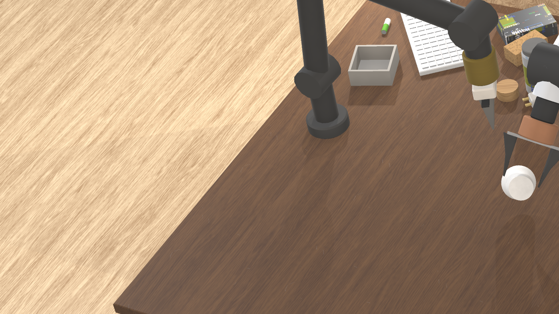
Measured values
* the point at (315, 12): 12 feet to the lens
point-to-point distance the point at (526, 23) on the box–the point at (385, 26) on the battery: 1 foot
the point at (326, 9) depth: 16.5 feet
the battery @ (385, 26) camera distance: 13.3 feet
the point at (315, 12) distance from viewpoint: 12 feet
